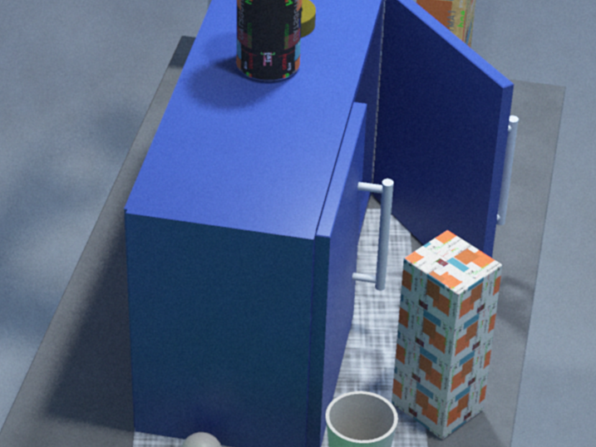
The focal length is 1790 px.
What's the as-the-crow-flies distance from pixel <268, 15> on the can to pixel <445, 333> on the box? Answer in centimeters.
36cm

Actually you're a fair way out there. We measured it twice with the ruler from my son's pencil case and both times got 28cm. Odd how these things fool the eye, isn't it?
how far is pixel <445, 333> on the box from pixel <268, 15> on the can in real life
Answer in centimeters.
28cm

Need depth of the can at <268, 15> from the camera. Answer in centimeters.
138cm

